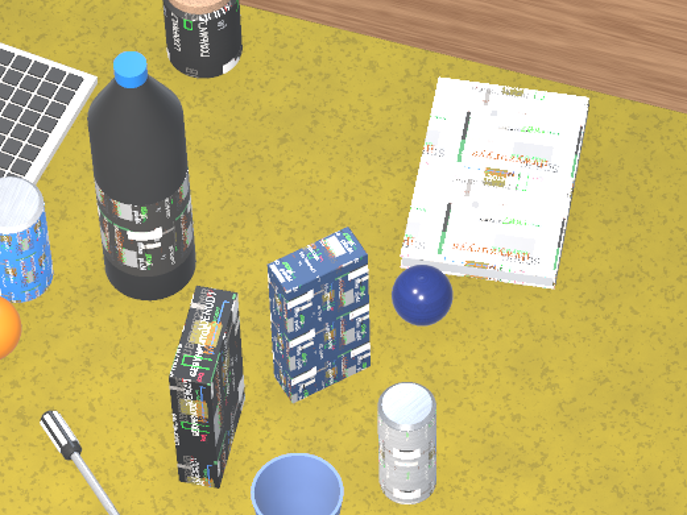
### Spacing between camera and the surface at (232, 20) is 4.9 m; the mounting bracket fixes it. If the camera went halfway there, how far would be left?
2.45 m

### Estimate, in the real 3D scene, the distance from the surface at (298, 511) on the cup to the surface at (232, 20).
roughly 0.65 m

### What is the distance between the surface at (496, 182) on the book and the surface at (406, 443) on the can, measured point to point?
roughly 0.46 m

